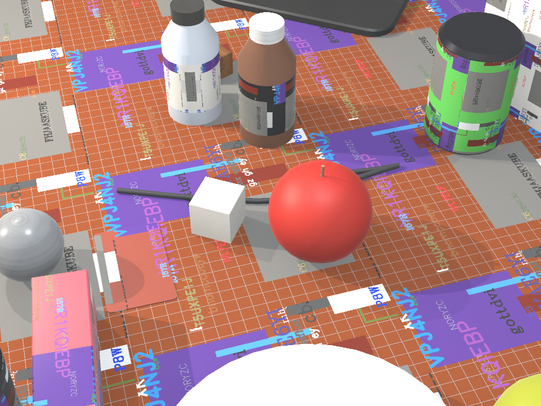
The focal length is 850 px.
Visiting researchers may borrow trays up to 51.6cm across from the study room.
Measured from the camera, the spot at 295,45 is 90.5cm away.
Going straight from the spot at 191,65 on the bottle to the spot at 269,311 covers 24.4cm.
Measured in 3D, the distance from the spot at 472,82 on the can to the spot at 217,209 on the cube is 24.2cm.
